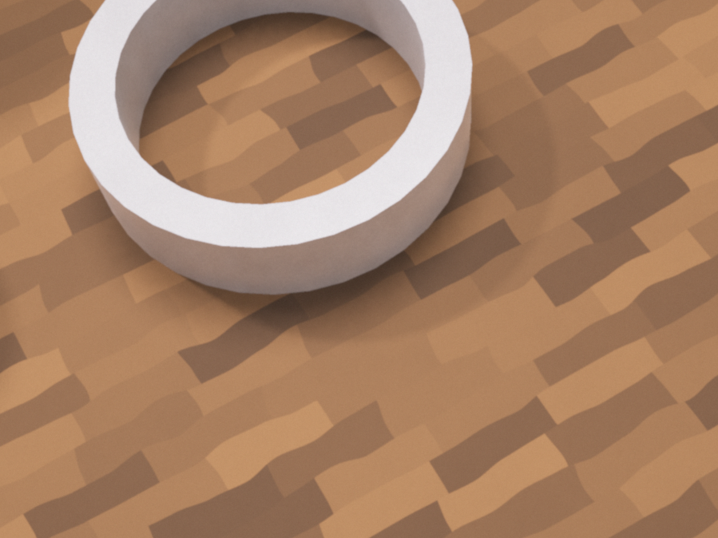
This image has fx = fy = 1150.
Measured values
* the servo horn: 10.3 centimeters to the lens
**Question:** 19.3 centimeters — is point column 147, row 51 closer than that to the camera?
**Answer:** no

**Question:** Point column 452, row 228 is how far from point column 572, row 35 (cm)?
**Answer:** In the real scene, point column 572, row 35 and point column 452, row 228 are separated by 6.8 centimeters, point to point.

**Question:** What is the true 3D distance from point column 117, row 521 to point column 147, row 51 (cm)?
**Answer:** Measured in 3D, the distance from point column 117, row 521 to point column 147, row 51 is 12.1 centimeters.

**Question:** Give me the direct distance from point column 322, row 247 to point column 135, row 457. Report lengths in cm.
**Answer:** From point column 322, row 247 to point column 135, row 457 it is 6.4 centimeters.

